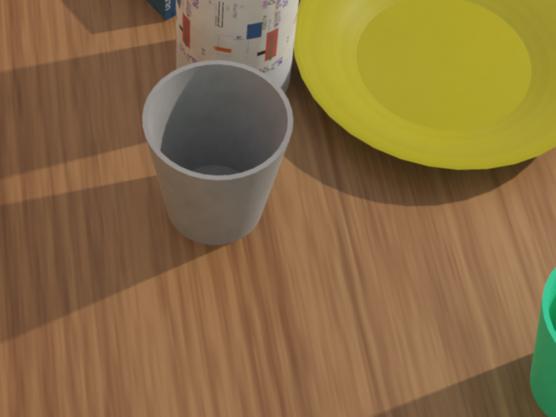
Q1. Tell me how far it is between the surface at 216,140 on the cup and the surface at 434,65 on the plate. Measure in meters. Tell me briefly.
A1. It's about 0.169 m.

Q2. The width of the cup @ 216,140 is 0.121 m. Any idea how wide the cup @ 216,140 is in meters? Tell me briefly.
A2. According to the information above, 0.121 m.

